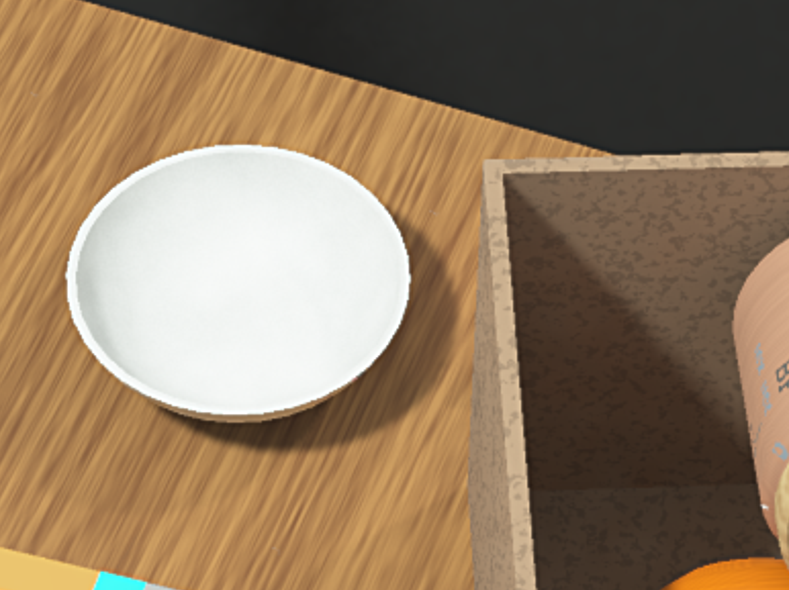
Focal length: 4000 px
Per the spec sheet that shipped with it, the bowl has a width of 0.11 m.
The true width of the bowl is 0.11 m.
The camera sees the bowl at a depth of 1.33 m.
